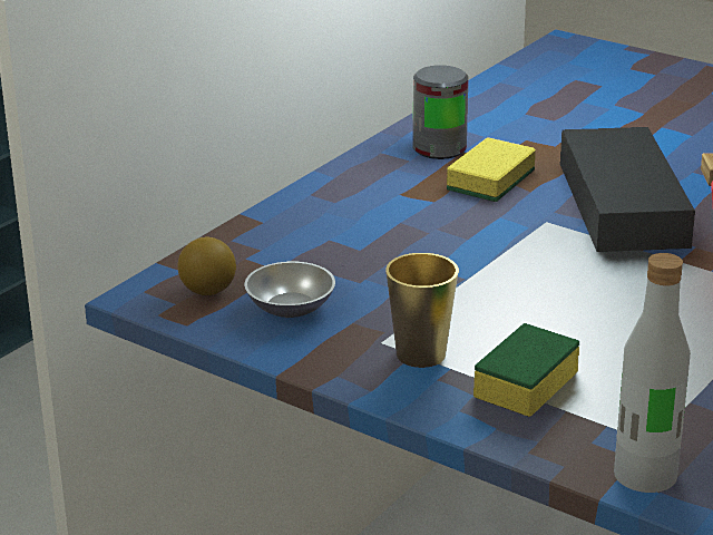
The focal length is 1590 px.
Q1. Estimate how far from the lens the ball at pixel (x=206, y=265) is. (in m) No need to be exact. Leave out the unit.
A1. 1.8

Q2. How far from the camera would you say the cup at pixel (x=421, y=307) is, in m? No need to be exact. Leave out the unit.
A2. 1.6

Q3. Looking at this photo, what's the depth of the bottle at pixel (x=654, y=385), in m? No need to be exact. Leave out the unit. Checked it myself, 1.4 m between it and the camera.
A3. 1.4

